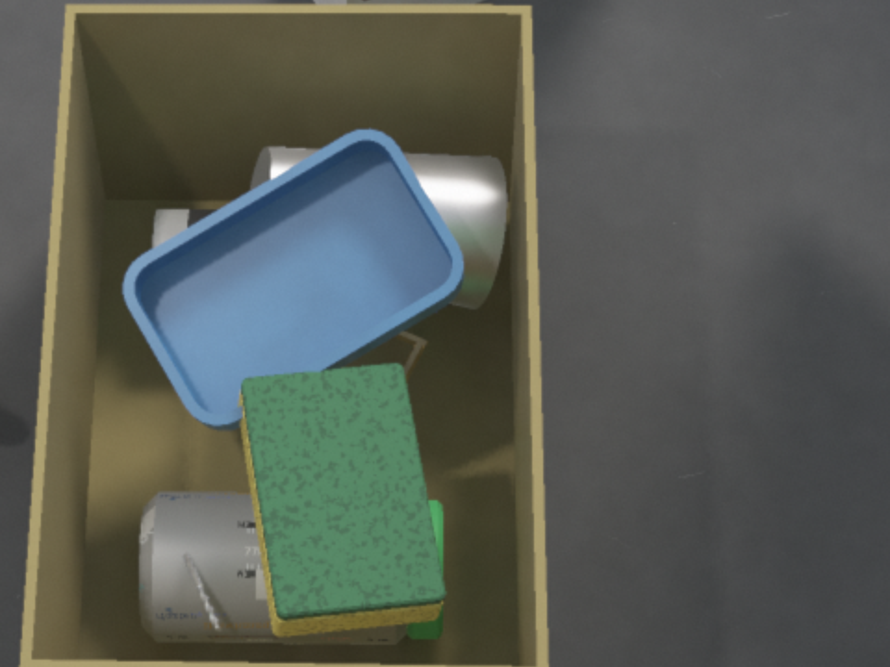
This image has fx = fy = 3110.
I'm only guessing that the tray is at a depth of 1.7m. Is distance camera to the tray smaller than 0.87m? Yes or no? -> no
